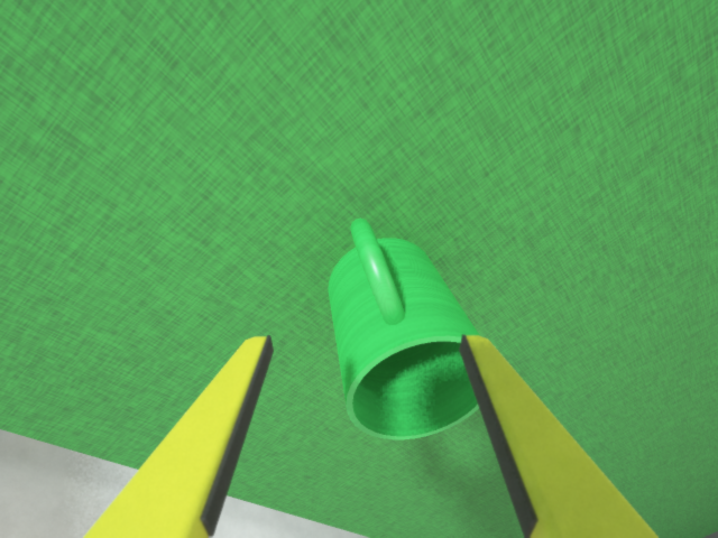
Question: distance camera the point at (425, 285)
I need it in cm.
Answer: 17.5 cm.

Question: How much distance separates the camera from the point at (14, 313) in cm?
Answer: 20 cm.

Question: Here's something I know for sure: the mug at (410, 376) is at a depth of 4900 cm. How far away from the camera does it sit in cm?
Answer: About 21.1 cm, going by the photo. Is 4900 cm a typo?

